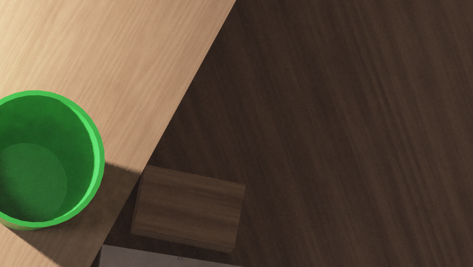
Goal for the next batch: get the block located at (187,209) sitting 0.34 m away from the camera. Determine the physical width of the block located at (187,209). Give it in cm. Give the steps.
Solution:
Distance ~ 224.7 cm
Edge pixels: (181, 243), (194, 174)
Apparent size = sqrt((194 - 181)**2 + (243 - 174)**2) = 70 px
Focal length ~ 2920 px
True size = distance * apparent size / focal length = 224.7 * 70 / 2920 = 5.4 cm
